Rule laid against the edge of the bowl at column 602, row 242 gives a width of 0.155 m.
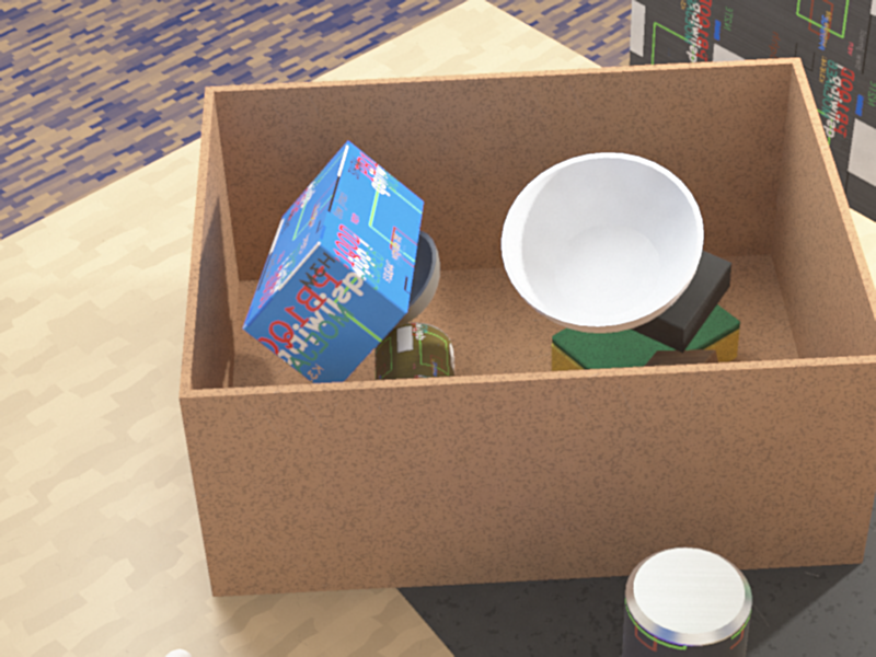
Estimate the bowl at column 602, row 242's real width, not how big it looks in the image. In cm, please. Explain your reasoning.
Physical size ≈ 15.5 cm, as given
Answer: 15.5 cm
